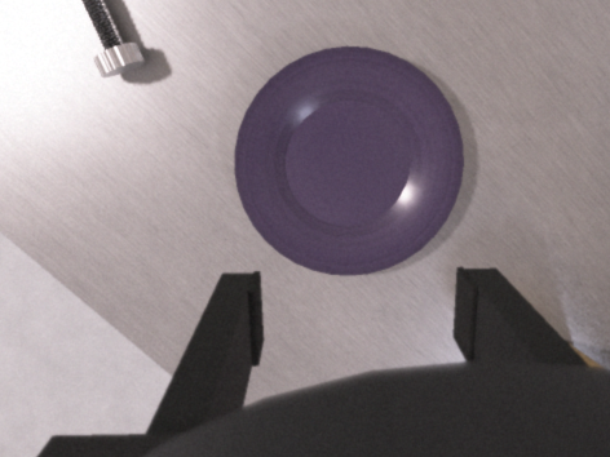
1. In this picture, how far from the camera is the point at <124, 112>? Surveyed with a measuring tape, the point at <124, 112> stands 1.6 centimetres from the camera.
That 1.6 centimetres doesn't fit this picture. I'd estimate 37.9 centimetres.
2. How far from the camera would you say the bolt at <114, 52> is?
34.3 centimetres
